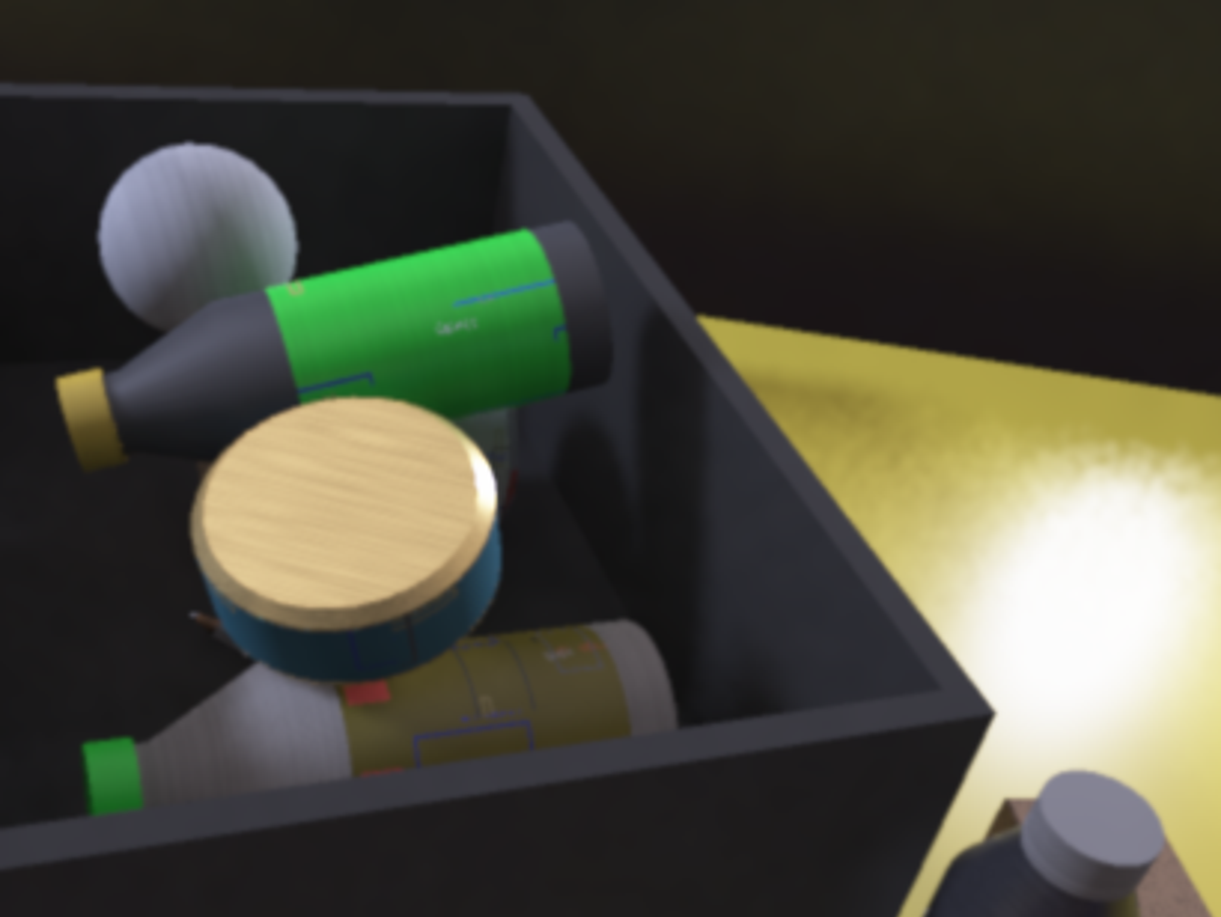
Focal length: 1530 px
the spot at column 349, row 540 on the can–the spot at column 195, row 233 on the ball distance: 15 cm
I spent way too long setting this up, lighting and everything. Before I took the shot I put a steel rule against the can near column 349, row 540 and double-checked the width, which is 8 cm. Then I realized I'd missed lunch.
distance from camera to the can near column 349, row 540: 41 cm
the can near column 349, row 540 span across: 8 cm
